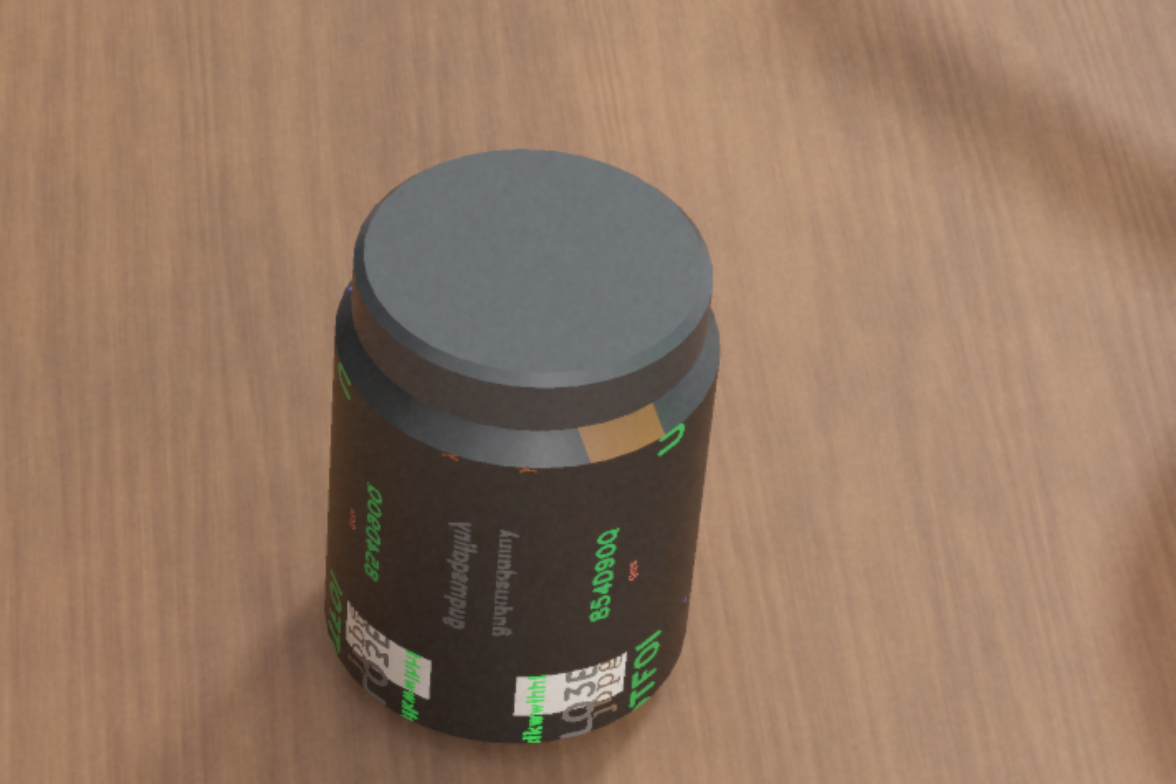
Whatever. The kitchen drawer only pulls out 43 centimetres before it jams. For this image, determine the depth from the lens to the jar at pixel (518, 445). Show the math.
Physical size ≈ 7.4 cm
Edges: (331, 438), (707, 454)
Size in the image = sqrt((707 - 331)^2 + (454 - 438)^2) = 376 px
Focal length ≈ 4290 px
Distance = focal length * physical size / size in the image = 4290 * 7.4 / 376 = 84.4 cm
